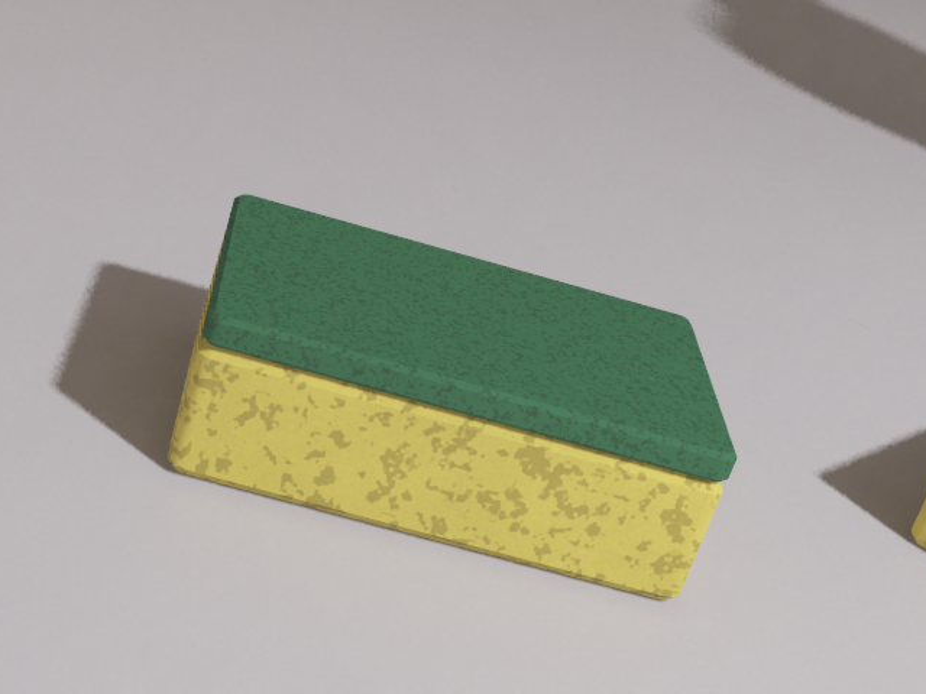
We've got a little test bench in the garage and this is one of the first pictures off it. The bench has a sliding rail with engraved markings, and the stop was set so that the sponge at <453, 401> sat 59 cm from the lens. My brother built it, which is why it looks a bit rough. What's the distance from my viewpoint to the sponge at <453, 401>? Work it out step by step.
Distance from the camera ≈ 59.0 cm (given)
So the depth is 59.0 cm.
